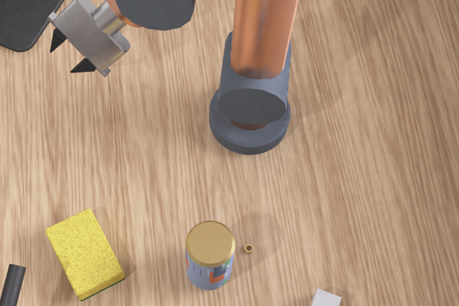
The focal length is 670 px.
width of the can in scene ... 0.062 m.
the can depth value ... 0.88 m.
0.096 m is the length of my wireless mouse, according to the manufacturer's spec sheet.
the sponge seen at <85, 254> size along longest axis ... 0.118 m.
